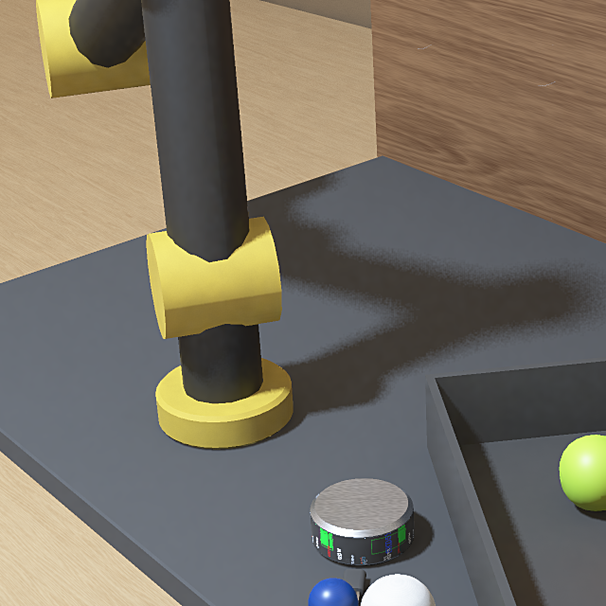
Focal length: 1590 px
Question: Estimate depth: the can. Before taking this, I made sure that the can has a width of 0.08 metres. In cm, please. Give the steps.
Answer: Real span = 8.0 cm (from the question)
Opposite edges: (311, 524), (413, 520)
Span in the image = √((413 - 311)² + (524 - 520)²) = 102 px
Distance from the camera = focal length · real span / span in the image = 1590 · 8.0 / 102 = 124.7 cm
